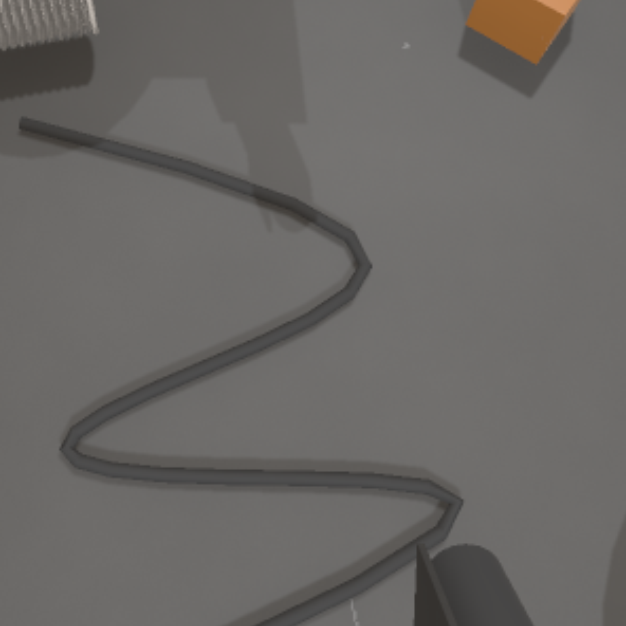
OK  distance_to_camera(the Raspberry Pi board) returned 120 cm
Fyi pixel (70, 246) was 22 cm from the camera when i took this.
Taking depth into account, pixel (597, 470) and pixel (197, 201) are 11.5 cm apart.
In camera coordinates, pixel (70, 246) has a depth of 22 cm.
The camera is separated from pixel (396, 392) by 21.7 cm.
